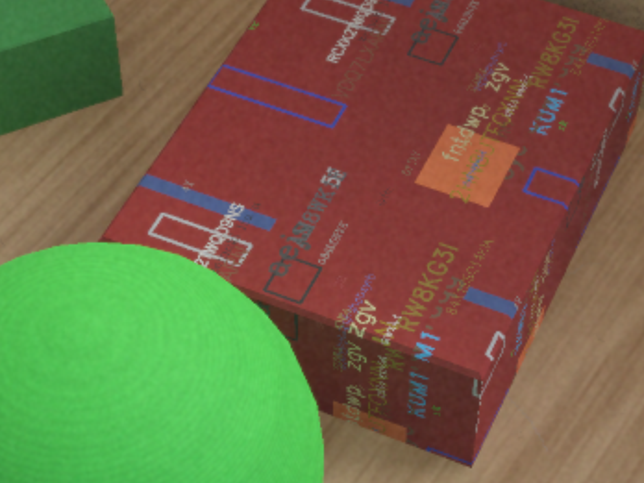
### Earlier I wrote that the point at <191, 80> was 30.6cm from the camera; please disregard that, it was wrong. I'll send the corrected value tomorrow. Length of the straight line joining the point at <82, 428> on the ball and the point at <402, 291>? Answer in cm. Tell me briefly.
Just about 7.5cm.

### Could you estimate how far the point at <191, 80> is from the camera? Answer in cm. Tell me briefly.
Around 35.2cm.

